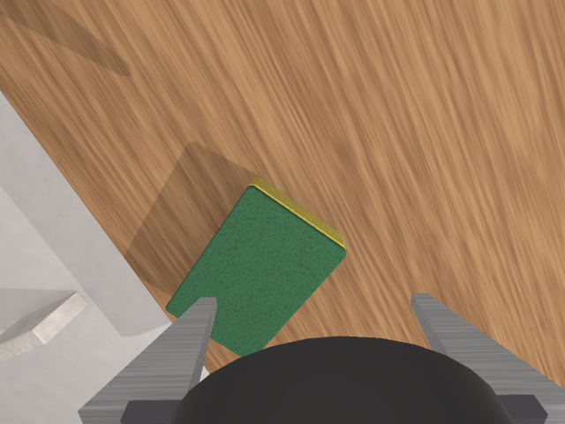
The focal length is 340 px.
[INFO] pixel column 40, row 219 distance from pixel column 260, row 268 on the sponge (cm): 121.1
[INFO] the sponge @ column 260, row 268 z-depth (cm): 21
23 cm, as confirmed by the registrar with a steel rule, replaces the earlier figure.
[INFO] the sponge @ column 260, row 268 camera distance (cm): 23
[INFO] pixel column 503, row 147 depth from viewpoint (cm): 21.2
